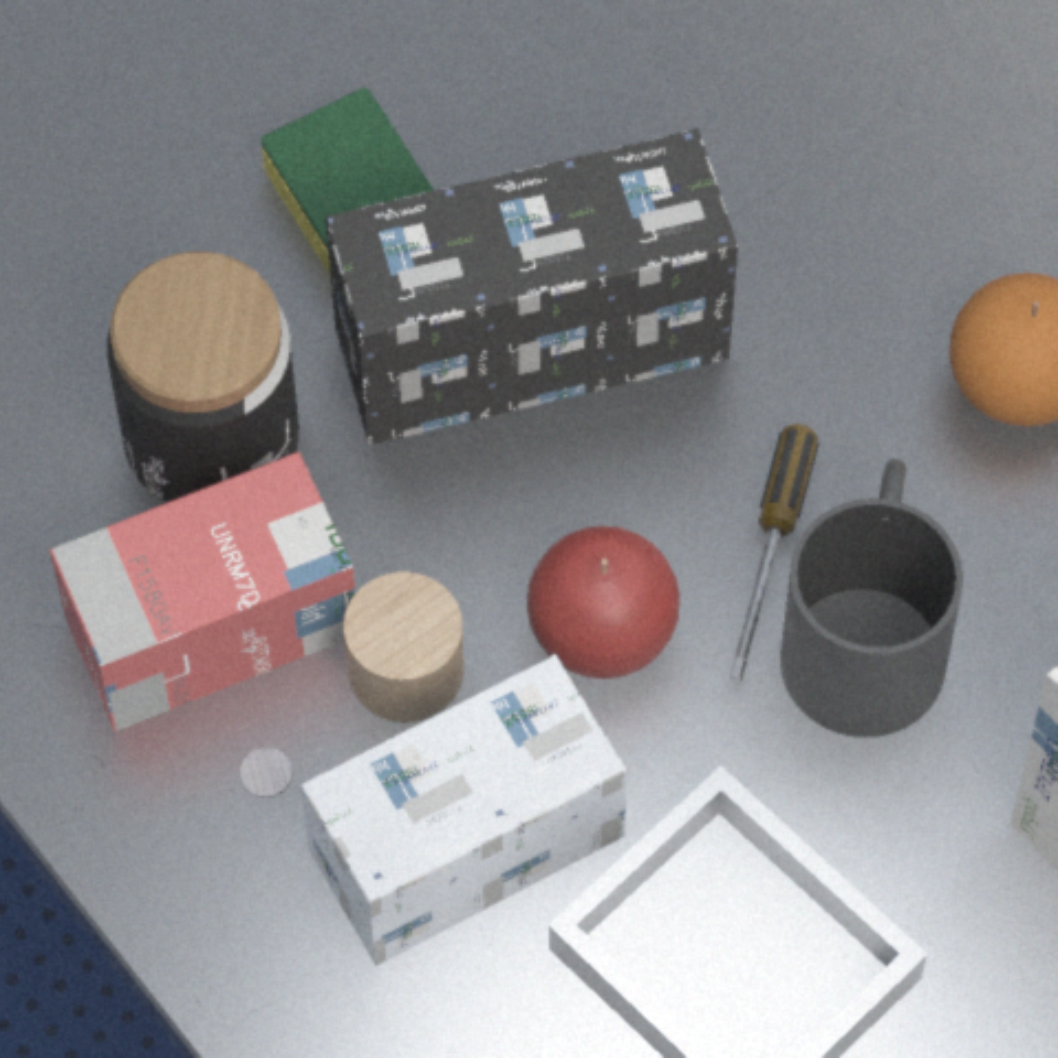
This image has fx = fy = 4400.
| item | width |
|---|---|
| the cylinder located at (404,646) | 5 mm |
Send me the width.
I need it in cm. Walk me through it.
5 mm can't be right, so I'll go by the picture.
Distance from the camera ≈ 192.5 cm
Edges: (347, 648), (461, 648)
Size in the image = 461 - 347 = 114 px
Real size = distance from the camera · size in the image / focal length = 192.5 · 114 / 4400 = 5.0 cm
